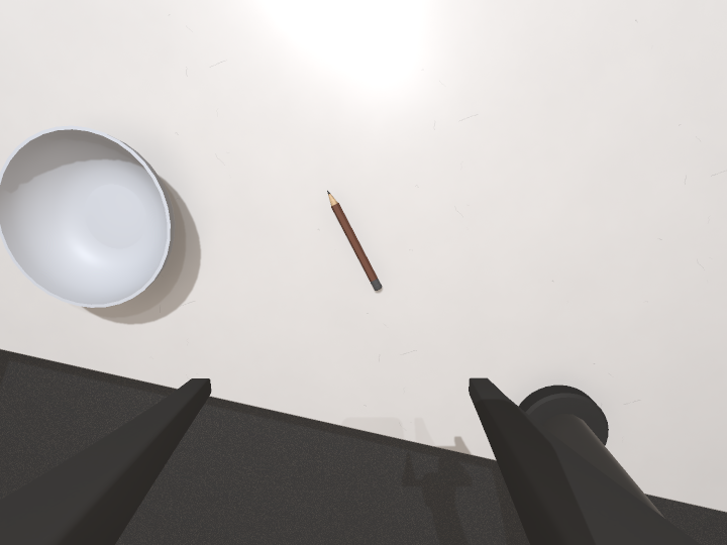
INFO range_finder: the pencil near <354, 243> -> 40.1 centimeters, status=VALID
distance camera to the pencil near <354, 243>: 40.1 centimeters
